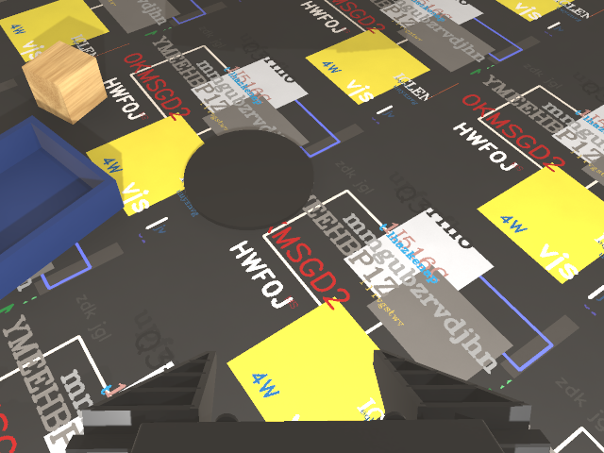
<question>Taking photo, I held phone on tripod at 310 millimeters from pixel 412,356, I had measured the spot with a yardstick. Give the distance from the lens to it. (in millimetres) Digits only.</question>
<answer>310</answer>
